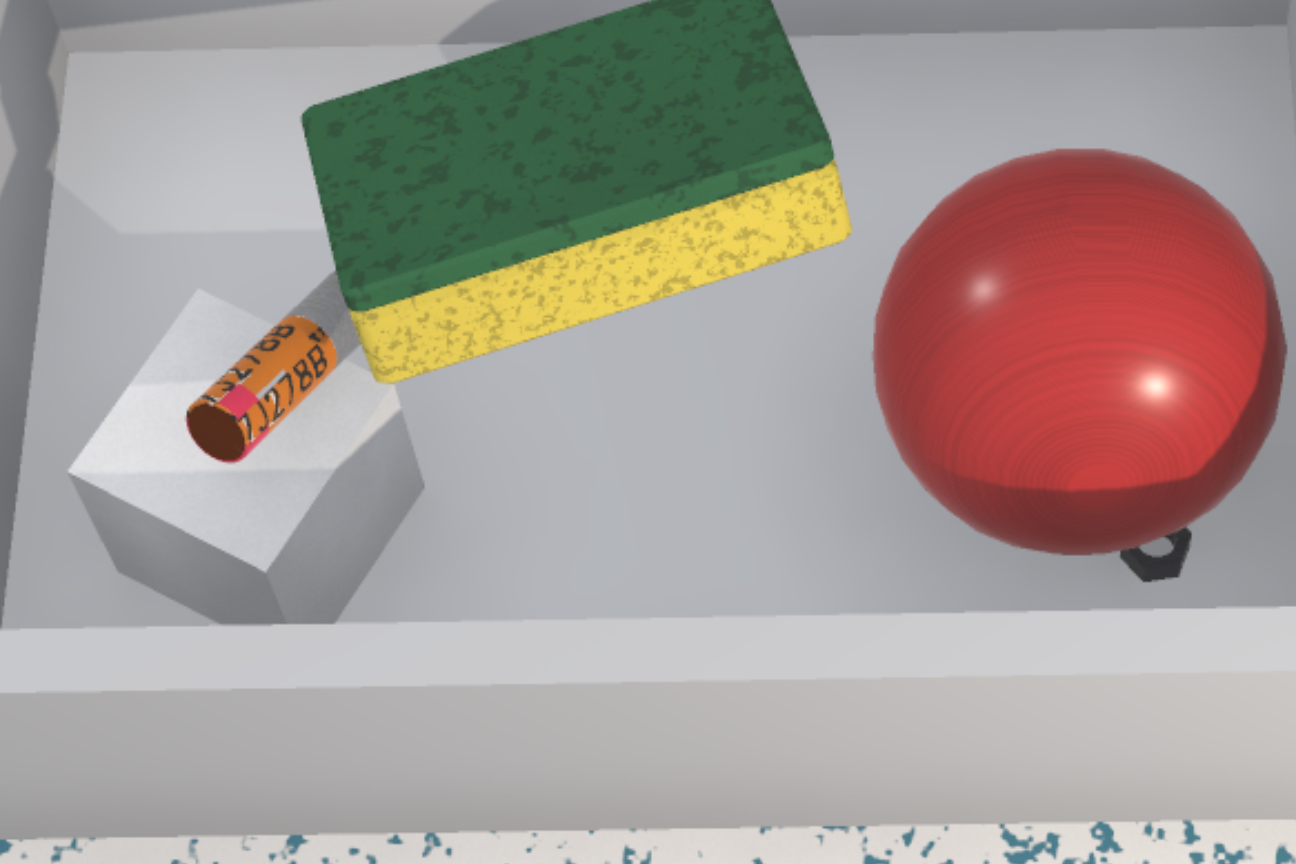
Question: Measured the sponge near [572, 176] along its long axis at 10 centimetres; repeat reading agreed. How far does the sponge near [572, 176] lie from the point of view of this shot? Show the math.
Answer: Actual size ~ 10.0 cm (given)
Opposite edges: (331, 251), (813, 100)
Size in the image = sqrt((813 - 331)**2 + (251 - 100)**2) = 505 px
Focal length ~ 3490 px
Distance from the camera = focal length * actual size / size in the image = 3490 * 10.0 / 505 = 69.1 cm
